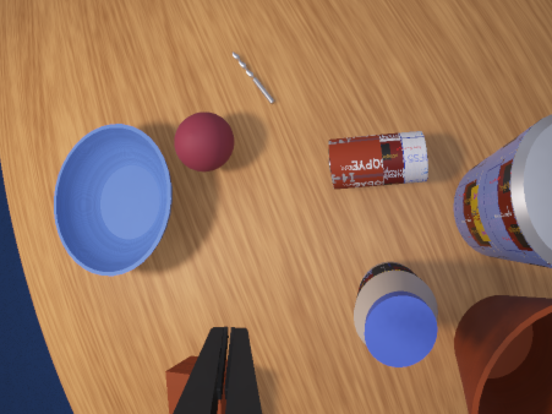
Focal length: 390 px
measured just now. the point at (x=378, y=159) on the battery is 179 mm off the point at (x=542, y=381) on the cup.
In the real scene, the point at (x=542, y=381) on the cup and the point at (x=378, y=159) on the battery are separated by 179 mm, point to point.
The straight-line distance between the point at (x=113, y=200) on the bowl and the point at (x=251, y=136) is 129 mm.
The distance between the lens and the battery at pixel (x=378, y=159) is 231 mm.
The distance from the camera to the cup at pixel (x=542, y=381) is 190 mm.
